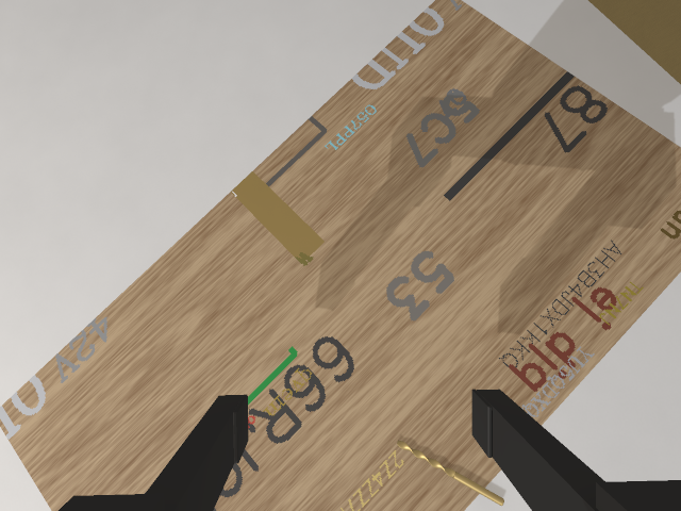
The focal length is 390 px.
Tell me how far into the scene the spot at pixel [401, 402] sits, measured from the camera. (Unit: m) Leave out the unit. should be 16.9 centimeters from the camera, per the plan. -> 0.197
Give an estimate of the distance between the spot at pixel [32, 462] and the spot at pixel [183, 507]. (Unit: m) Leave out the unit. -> 0.185
